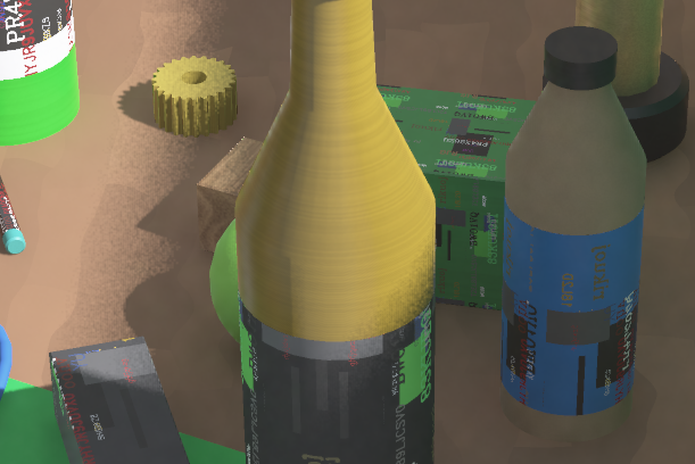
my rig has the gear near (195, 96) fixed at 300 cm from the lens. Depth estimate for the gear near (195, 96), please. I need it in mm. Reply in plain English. Along the camera's viewing axis, the gear near (195, 96) is 3000 mm out.
